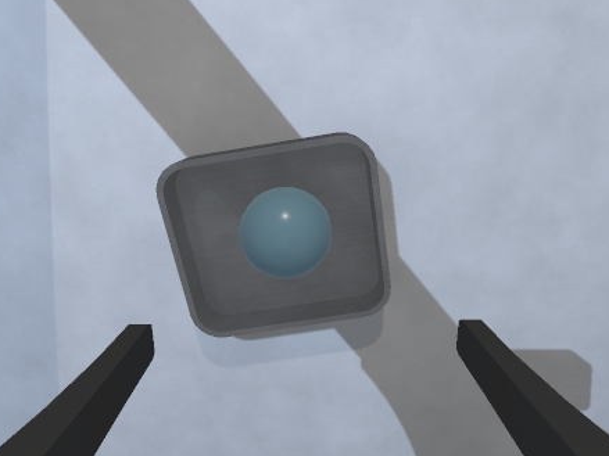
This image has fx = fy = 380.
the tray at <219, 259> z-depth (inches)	10.7
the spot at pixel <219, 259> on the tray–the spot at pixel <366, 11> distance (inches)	7.4
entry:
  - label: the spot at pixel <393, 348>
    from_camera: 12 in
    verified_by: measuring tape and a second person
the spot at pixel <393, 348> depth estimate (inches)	12
